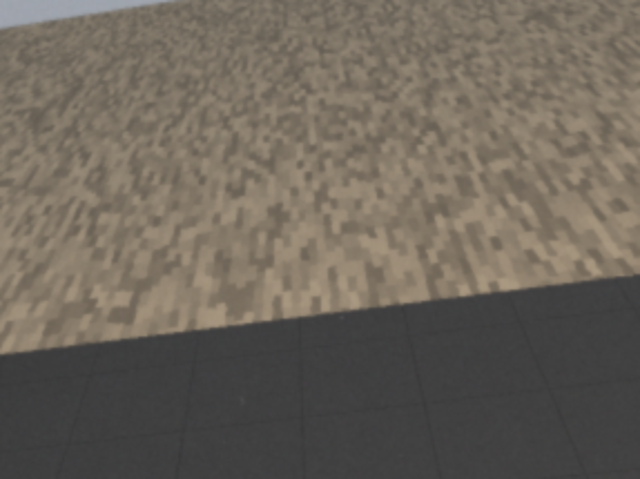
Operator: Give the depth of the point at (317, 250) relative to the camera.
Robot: 1927 millimeters
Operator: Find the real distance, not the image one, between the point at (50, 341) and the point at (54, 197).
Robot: 760 millimeters
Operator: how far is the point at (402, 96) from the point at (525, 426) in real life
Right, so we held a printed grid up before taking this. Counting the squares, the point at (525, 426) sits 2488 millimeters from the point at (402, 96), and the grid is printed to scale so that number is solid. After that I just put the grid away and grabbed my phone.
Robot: 2488 millimeters
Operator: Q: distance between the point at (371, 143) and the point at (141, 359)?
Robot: 2105 millimeters
